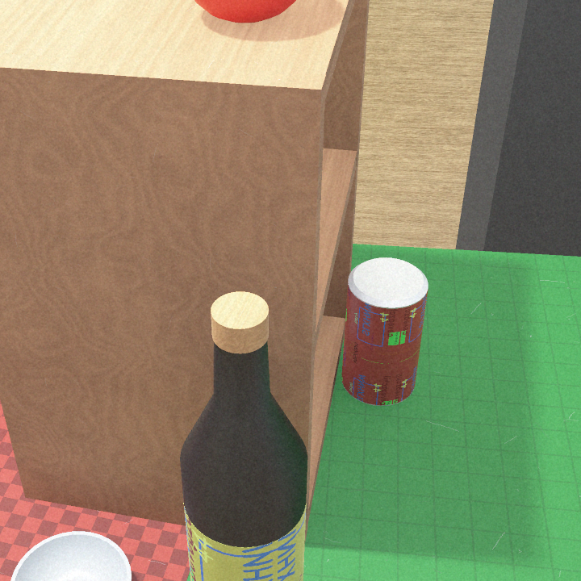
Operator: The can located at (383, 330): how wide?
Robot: 6.4 cm wide.
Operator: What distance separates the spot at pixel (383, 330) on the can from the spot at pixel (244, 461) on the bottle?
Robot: My estimate is 29.3 cm.
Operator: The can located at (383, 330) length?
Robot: Roughly 13.2 cm at its longest.
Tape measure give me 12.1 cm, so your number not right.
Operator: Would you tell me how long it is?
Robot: 12.1 cm, as you mentioned.
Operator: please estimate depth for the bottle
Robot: That's 48 cm.
